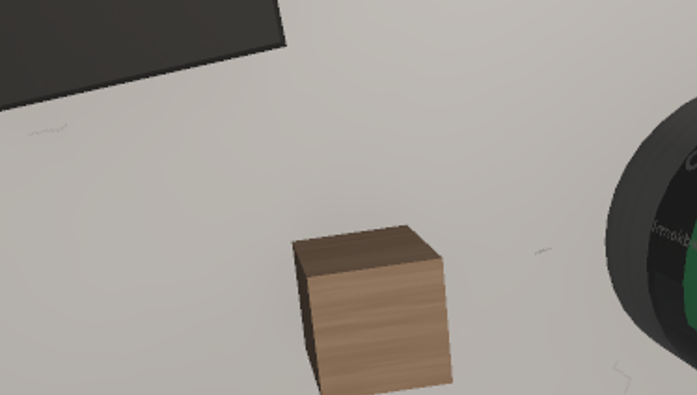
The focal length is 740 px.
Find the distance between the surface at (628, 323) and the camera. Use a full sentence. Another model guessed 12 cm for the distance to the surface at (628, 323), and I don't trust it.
The surface at (628, 323) sits 17 cm from the camera.
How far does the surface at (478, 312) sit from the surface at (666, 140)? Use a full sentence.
The segment joining the surface at (666, 140) and the surface at (478, 312) has a length of 5 cm.
